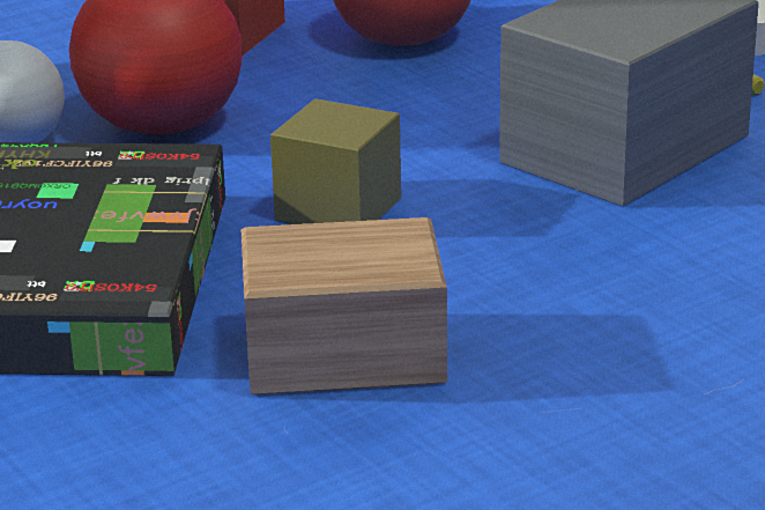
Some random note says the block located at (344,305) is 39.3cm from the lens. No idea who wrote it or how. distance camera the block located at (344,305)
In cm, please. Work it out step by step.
Actual size ≈ 5.8 cm
Opposite edges: (245, 311), (447, 299)
Apparent size = sqrt((447 - 245)^2 + (311 - 299)^2) = 202 px
Focal length ≈ 1990 px
Distance = focal length * actual size / apparent size = 1990 * 5.8 / 202 = 57.1 cm
